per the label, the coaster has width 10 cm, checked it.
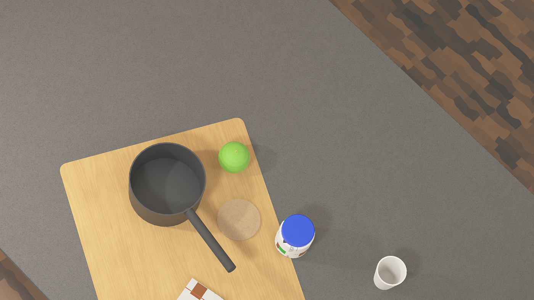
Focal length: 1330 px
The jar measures 8 cm across.
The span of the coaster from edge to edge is 10 cm.
